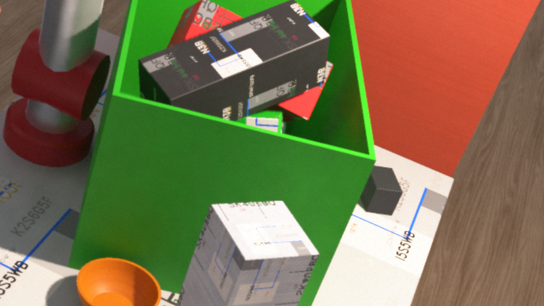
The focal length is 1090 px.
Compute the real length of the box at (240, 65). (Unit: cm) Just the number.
19.2

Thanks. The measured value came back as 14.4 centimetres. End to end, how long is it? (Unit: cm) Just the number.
14.4

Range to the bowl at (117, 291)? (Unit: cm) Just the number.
85.8

